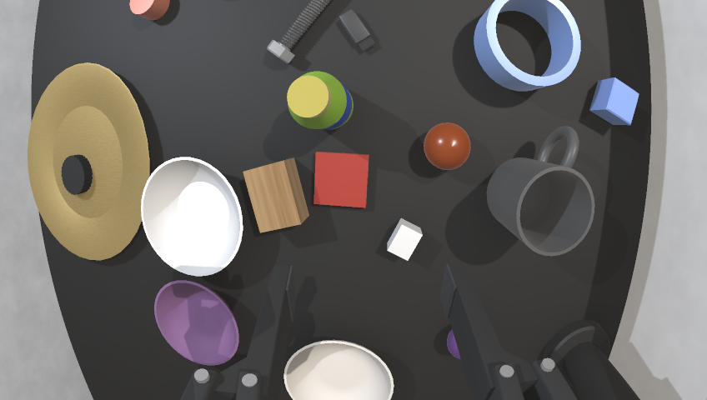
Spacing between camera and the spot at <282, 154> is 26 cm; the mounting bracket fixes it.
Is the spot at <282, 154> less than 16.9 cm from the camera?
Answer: no
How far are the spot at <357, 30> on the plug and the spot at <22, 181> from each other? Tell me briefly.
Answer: It comes to 45.1 cm.
